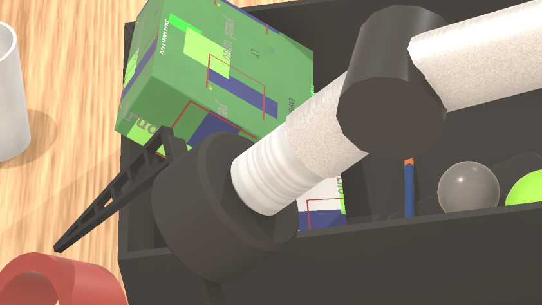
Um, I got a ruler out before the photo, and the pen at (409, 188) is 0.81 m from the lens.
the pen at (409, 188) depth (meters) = 0.81
